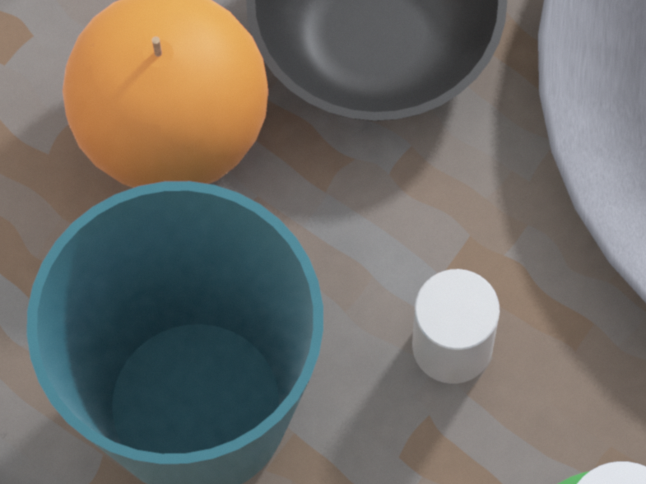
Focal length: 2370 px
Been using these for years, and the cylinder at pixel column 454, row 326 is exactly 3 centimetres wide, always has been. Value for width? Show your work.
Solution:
Actual size ≈ 3.0 cm (given)
There's nothing to calculate: the width is 3.0 cm.
